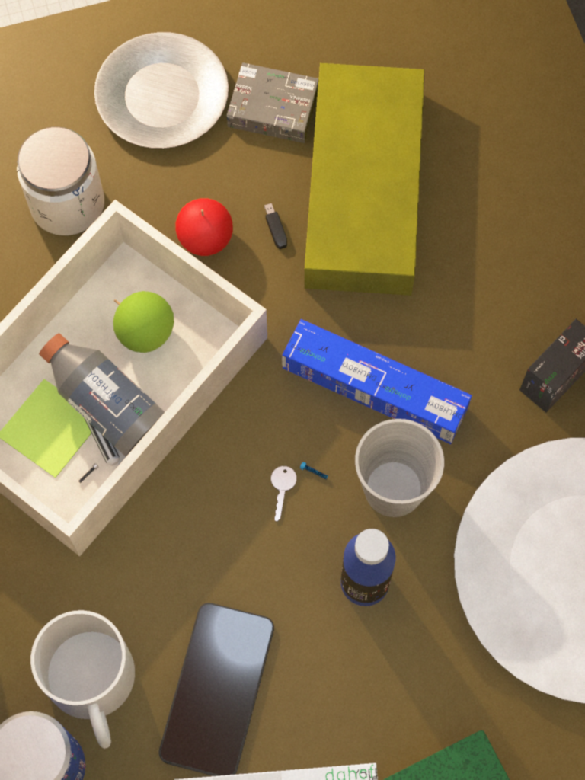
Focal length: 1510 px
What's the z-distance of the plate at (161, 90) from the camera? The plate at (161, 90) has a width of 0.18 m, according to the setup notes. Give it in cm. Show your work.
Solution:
Real size ≈ 18.0 cm (from the question)
Edges: (94, 89), (227, 89)
Size in the image = 227 − 94 = 133 px
Distance = focal length × real size / size in the image = 1510 × 18.0 / 133 = 204.4 cm
